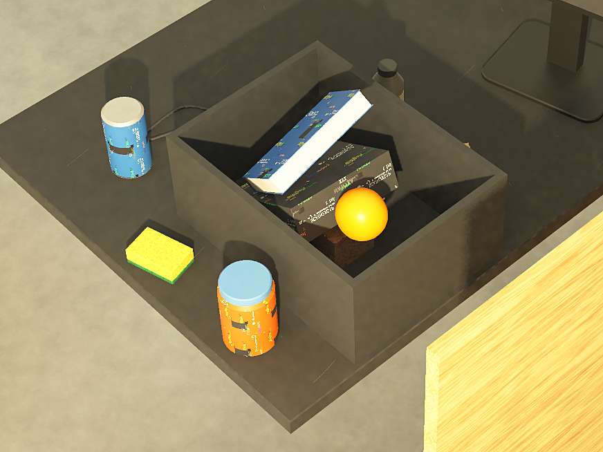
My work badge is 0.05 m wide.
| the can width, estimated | 0.06 m |
